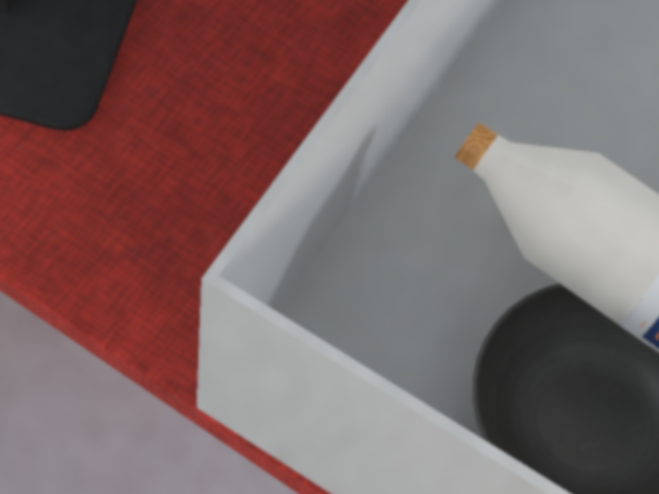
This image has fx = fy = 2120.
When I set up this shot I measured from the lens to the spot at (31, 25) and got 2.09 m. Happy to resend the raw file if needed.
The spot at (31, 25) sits 2.09 m from the camera.
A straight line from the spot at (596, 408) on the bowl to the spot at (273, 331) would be 0.4 m long.
